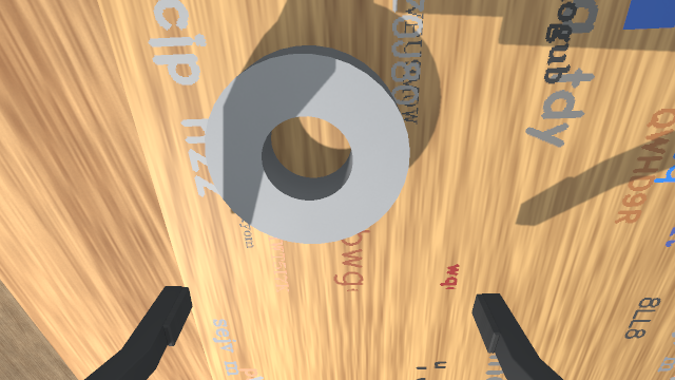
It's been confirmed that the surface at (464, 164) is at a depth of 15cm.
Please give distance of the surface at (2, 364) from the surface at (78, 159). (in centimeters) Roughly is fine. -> Around 151cm
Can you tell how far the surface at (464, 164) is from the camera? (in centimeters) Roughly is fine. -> 15cm
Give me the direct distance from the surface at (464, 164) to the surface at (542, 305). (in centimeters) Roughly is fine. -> Around 9cm
